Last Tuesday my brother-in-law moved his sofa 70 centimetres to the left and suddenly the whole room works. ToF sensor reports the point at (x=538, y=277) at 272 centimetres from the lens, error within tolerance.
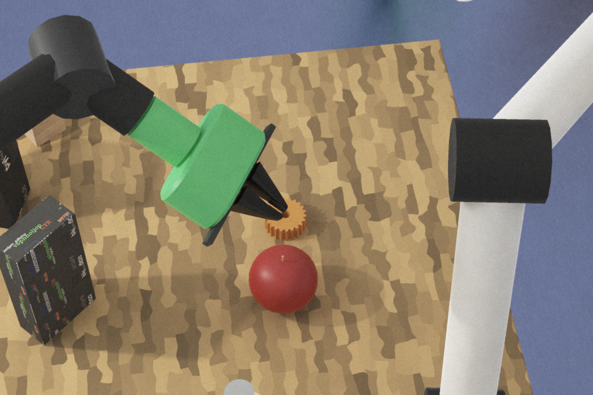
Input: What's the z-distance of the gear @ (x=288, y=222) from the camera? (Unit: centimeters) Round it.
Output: 172 centimetres from the camera.
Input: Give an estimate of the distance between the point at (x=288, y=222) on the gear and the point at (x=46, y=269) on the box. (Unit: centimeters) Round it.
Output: Straight line: 35 centimetres.
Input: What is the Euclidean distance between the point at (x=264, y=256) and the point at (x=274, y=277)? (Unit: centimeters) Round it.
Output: I get 4 centimetres.
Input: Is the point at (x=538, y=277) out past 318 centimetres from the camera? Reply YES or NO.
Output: NO
